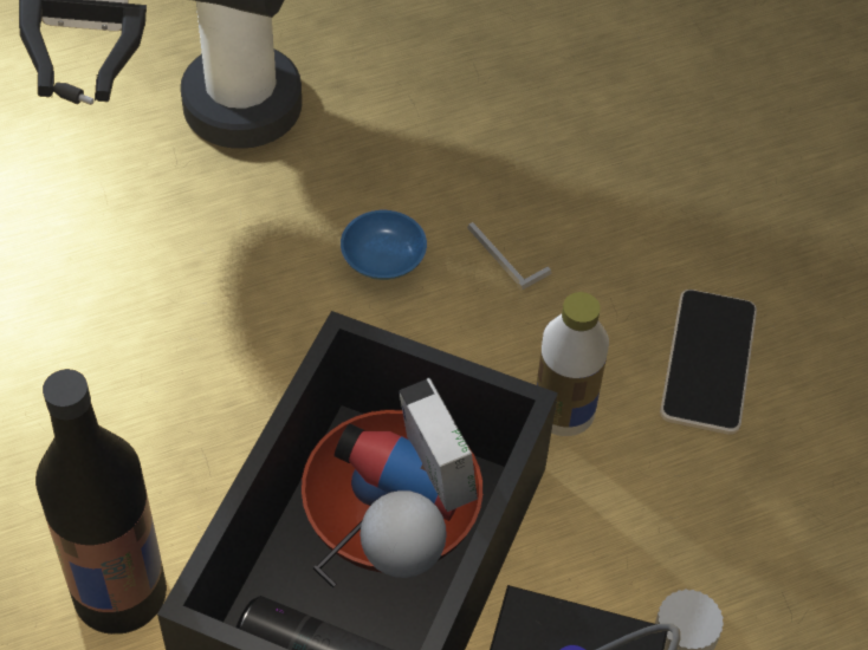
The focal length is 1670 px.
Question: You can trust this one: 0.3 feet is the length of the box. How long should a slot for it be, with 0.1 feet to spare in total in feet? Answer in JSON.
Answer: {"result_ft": 0.4}

